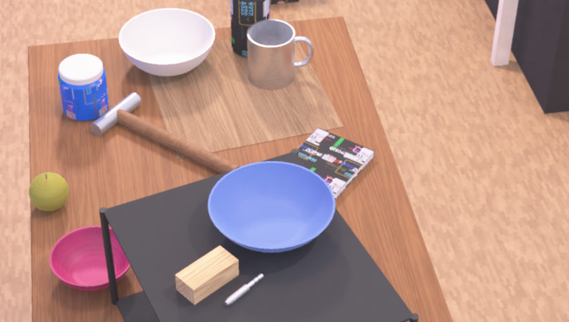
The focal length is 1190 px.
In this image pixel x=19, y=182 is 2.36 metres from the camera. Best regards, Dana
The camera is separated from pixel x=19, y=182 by 2.36 metres.
